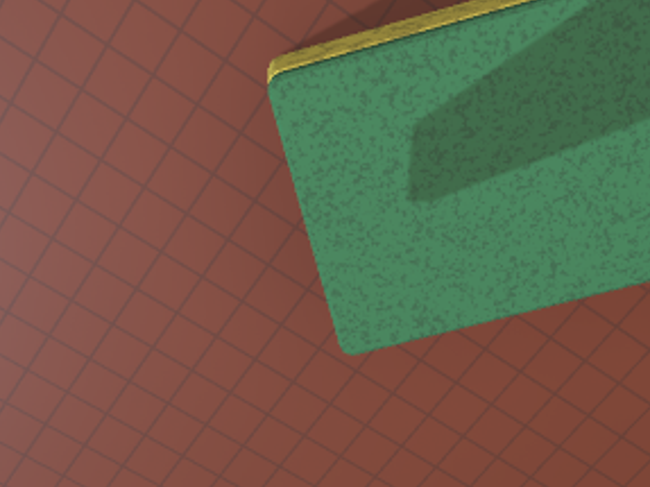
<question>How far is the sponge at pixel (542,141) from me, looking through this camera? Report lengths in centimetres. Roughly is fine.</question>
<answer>21 cm</answer>
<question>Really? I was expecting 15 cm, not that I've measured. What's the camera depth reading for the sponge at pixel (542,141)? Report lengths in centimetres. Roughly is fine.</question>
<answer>21 cm</answer>
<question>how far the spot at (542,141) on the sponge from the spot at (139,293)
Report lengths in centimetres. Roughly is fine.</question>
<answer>11 cm</answer>
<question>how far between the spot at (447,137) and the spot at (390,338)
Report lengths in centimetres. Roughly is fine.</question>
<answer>5 cm</answer>
